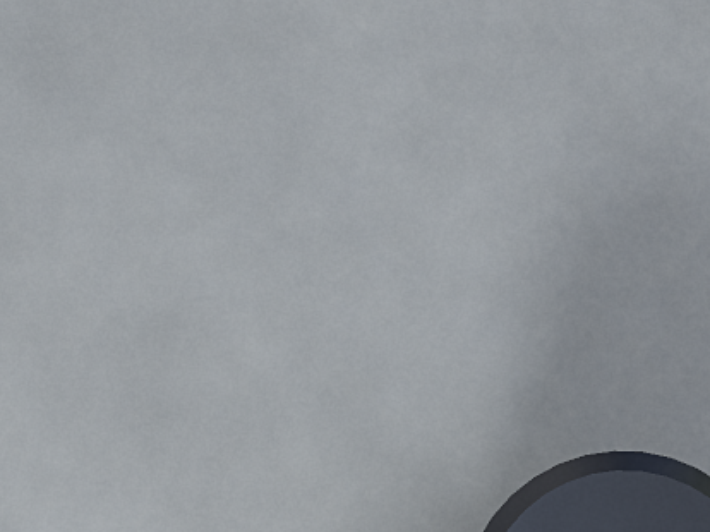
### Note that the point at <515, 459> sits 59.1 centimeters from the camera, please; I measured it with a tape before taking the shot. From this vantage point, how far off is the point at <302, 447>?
59.5 centimeters

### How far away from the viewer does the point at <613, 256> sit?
59.5 centimeters

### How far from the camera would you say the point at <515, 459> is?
59.1 centimeters

